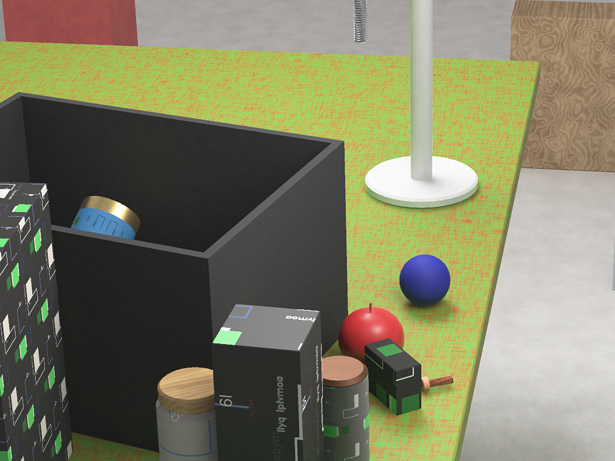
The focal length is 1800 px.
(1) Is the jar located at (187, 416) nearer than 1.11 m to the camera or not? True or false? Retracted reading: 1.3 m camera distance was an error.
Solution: False
